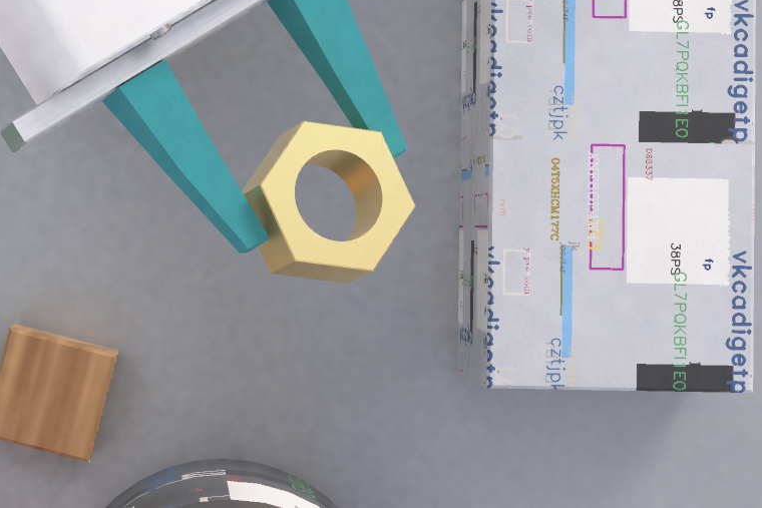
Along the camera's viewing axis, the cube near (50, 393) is 750 millimeters out.
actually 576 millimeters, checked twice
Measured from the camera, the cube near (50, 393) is 576 millimeters away.
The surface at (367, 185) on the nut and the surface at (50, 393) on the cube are 102 millimeters apart.
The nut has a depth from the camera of 506 millimeters.
